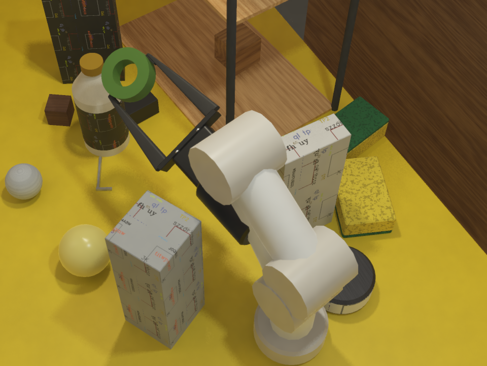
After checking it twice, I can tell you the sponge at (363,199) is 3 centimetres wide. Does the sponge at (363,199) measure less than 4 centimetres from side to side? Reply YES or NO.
YES.
